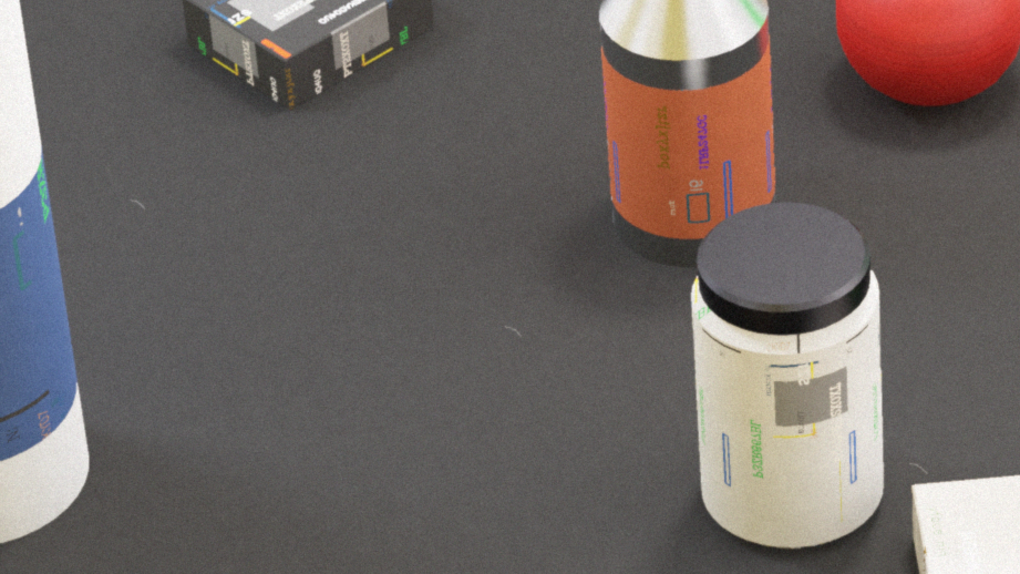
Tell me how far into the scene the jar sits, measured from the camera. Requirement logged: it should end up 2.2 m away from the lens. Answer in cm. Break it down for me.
Physical size ≈ 13.3 cm
Edges: (782, 203), (791, 547)
Size in the image = √((791 - 782)² + (547 - 203)²) = 344 px
Focal length ≈ 4950 px
Distance = focal length × physical size / size in the image = 4950 × 13.3 / 344 = 191.4 cm
